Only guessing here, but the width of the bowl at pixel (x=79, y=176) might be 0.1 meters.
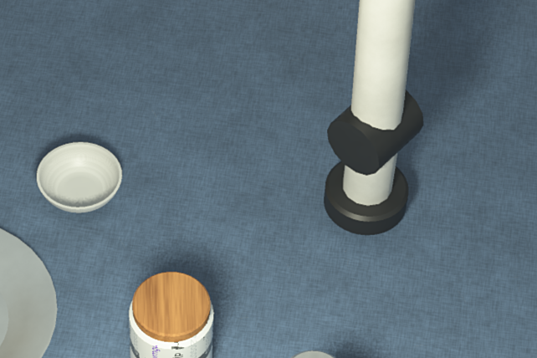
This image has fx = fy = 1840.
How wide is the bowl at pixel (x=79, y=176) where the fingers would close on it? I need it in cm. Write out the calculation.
Depth ~ 216.0 cm
Opposite edges: (37, 177), (120, 177)
Span in the image = 120 - 37 = 83 px
Physical span = depth * span in the image / focal length = 216.0 * 83 / 1840 = 9.7 cm
